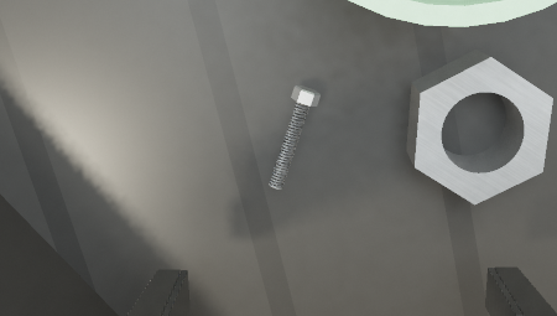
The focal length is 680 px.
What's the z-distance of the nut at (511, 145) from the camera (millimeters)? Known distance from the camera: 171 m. Roughly 171 mm. The 171 m figure must have the wrong number or unit.
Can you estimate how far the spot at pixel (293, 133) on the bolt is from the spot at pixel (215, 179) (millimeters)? 26 mm
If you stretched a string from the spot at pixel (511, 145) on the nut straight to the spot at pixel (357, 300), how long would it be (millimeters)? 63 mm
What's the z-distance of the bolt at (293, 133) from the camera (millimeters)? 181 mm
